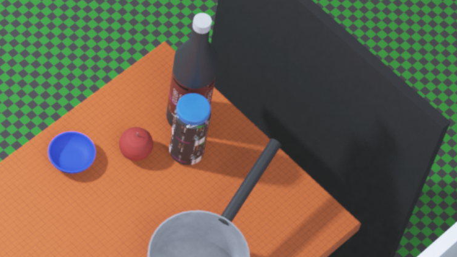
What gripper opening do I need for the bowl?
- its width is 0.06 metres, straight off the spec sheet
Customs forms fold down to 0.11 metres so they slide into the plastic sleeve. 0.06 metres.
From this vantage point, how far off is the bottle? 2.09 metres.
